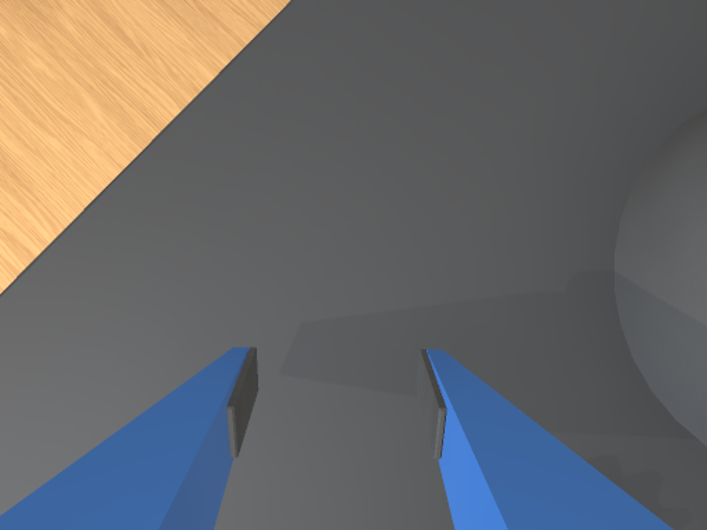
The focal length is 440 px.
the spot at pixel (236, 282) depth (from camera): 4.9 inches.
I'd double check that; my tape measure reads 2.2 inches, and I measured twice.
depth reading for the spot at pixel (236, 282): 2.2 inches.
